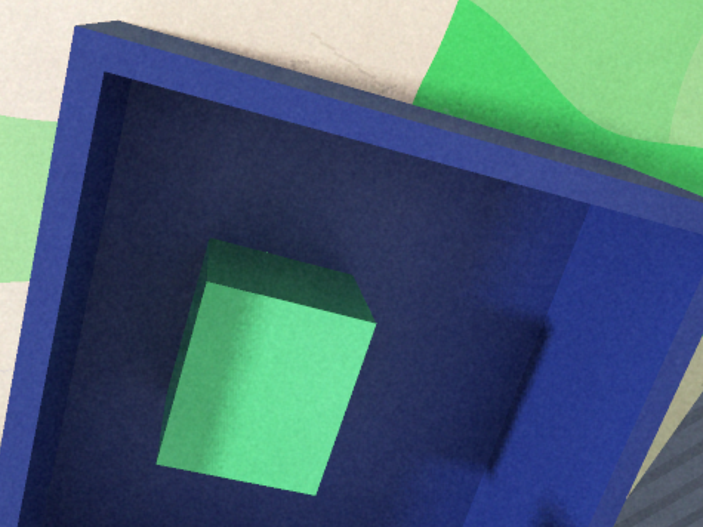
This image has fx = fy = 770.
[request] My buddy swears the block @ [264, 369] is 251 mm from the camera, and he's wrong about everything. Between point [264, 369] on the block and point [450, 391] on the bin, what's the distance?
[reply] About 70 mm.
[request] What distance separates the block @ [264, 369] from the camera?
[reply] About 174 mm.
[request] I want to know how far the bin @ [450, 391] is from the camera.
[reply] About 223 mm.
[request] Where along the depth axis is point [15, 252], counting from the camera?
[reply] About 194 mm.
